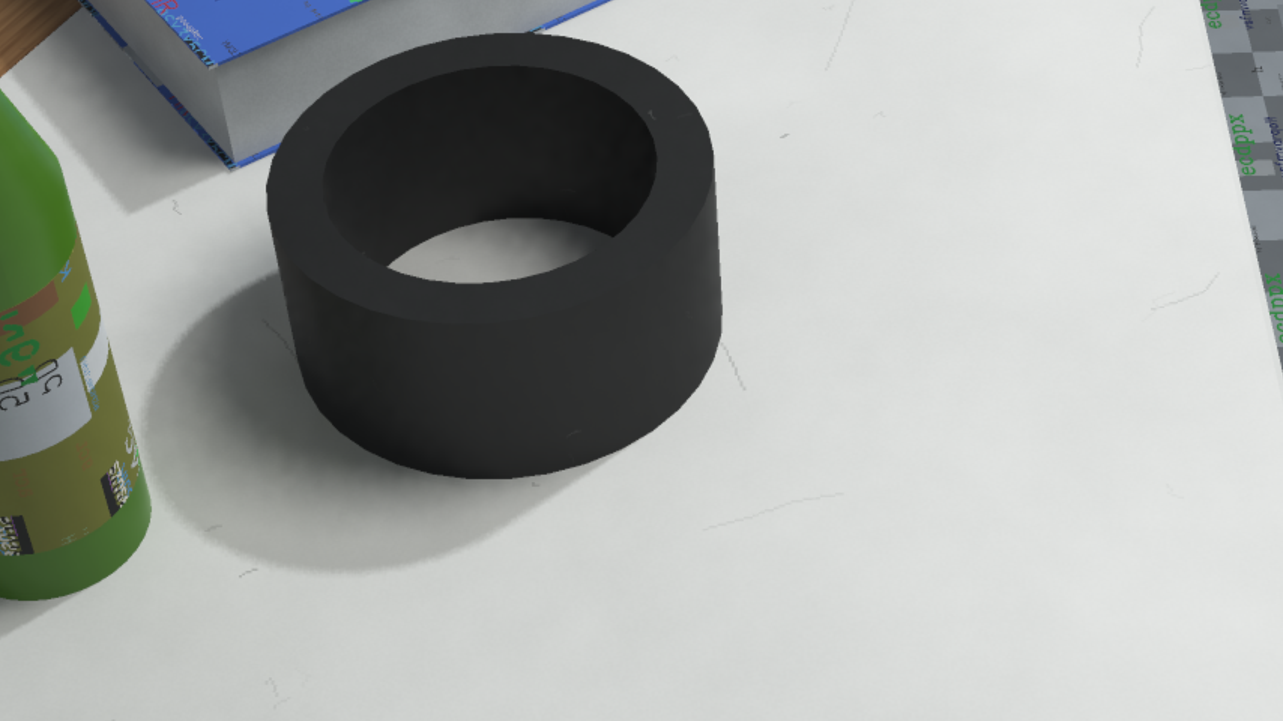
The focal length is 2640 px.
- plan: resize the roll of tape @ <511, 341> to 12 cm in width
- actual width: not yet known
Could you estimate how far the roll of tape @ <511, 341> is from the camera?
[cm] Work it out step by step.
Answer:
Real span ≈ 9.8 cm
Edge pixels: (283, 285), (718, 227)
Span in pixels = √((718 − 283)² + (285 − 227)²) = 439 px
Depth = focal length × real span ÷ span in pixels = 2640 × 9.8 ÷ 439 = 58.9 cm
